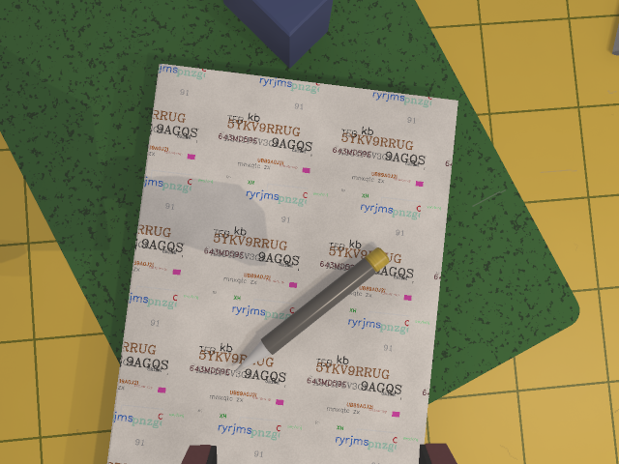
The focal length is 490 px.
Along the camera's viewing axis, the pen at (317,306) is 24.8cm out.
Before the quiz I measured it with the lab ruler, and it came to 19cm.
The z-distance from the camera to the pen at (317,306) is 19cm.
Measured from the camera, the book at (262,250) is 19.8cm away.
